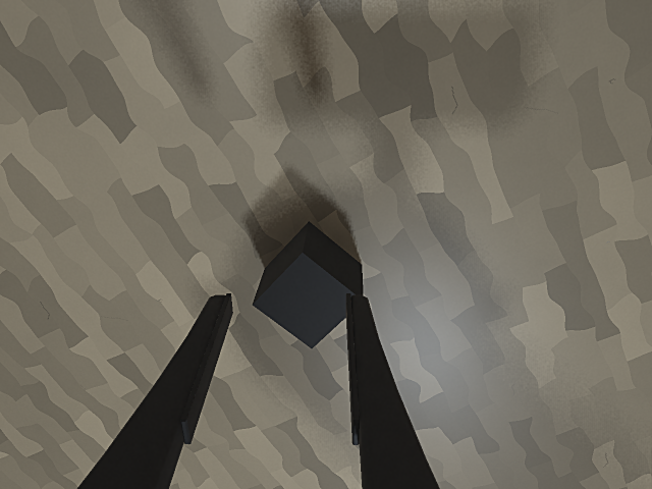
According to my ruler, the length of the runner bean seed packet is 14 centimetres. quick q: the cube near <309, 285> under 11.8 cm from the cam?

Nope.

